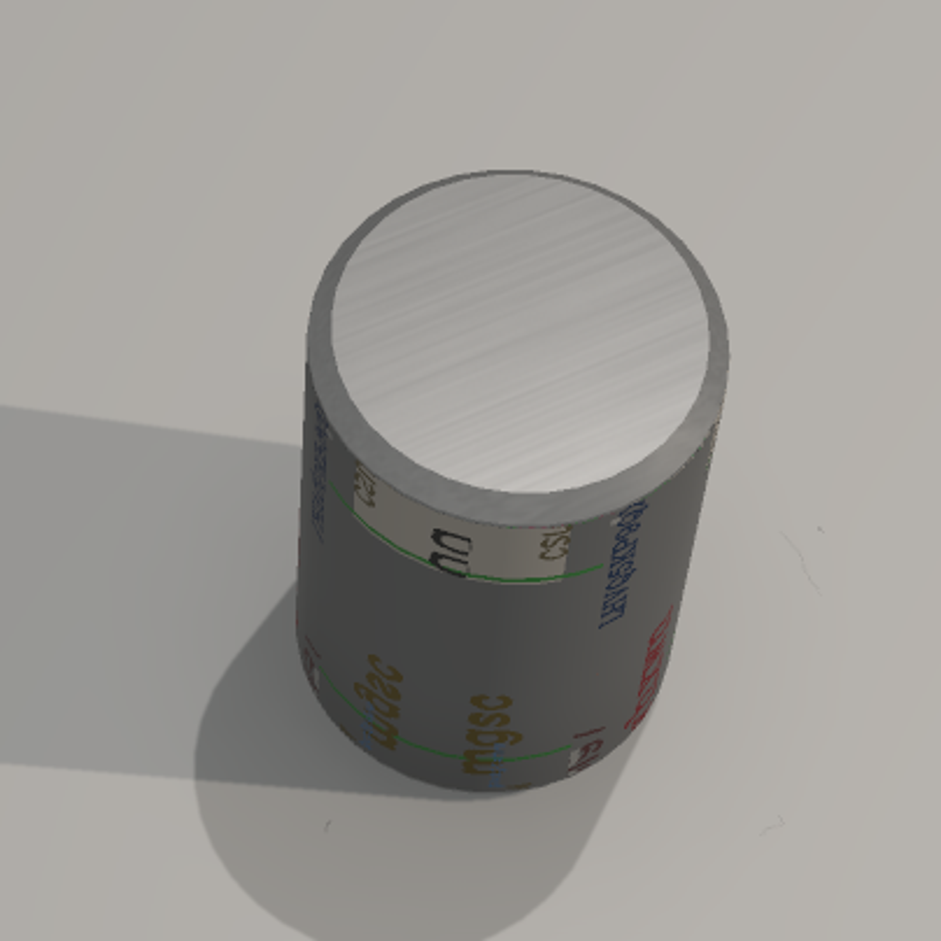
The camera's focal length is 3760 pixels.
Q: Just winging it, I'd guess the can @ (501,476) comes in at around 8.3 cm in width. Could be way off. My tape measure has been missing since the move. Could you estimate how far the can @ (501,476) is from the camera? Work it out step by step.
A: True size ≈ 7.2 cm
Opposite edges: (301, 474), (703, 490)
Size in the image = sqrt((703 - 301)^2 + (490 - 474)^2) = 402 px
Depth = focal length * true size / size in the image = 3760 * 7.2 / 402 = 67.3 cm
